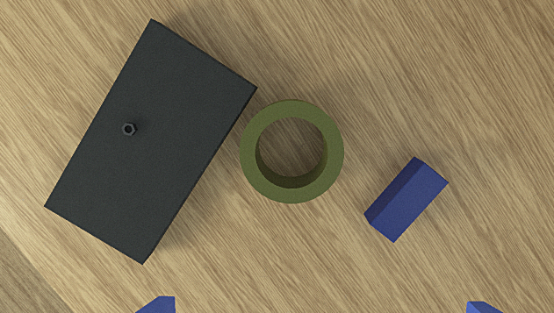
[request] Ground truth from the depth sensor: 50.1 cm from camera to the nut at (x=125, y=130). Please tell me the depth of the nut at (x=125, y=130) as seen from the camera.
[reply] 50.1 cm.
